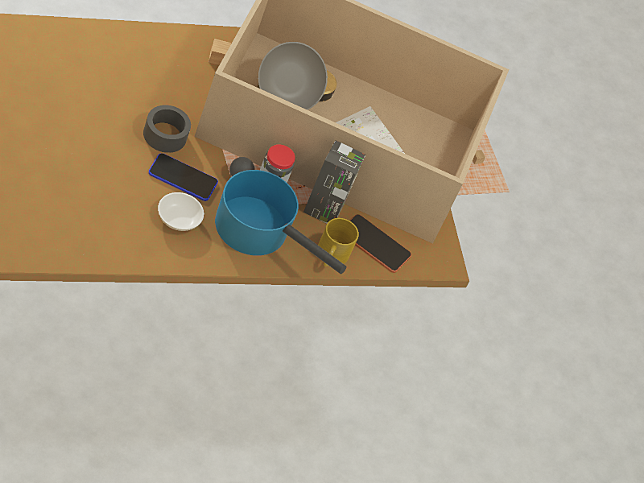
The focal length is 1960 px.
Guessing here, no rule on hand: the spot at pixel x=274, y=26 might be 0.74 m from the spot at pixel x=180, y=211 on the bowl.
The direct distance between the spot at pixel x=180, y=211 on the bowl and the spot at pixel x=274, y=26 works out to 0.61 m.
